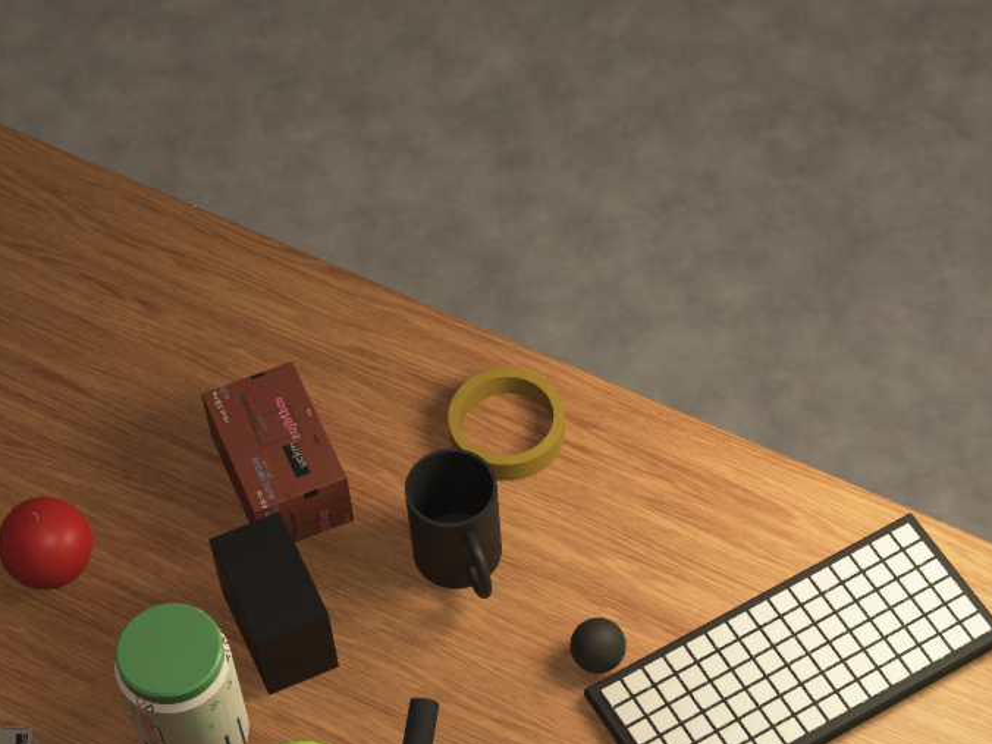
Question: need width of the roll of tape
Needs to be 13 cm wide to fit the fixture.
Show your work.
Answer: Depth: about 207.9 cm
Opposite edges: (449, 424), (564, 424)
Size in the image = 564 - 449 = 115 px
Focal length: about 2580 px
Real size = depth * size in the image / focal length = 207.9 * 115 / 2580 = 9.3 cm
